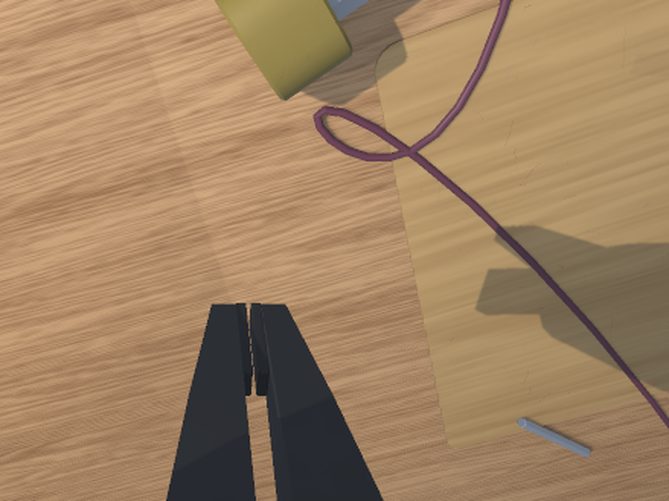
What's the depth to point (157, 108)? 216 mm
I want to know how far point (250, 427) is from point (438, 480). 144 mm
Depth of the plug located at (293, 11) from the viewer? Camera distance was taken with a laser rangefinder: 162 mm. 162 mm
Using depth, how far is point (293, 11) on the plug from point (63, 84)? 88 mm
